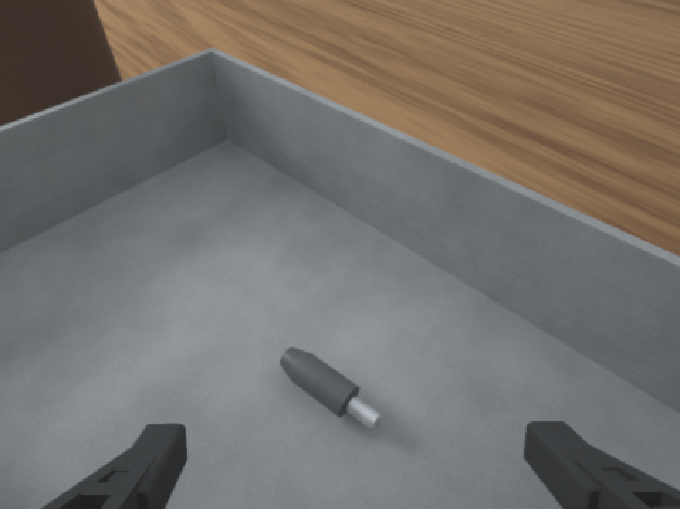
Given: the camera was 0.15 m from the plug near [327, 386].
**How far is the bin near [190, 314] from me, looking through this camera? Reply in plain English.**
Measured from the camera, the bin near [190, 314] is 0.185 m away.

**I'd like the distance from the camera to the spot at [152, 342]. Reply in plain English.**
Relative to the camera, the spot at [152, 342] sits at a depth of 0.175 m.

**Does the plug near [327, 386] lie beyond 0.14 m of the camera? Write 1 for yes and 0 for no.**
1

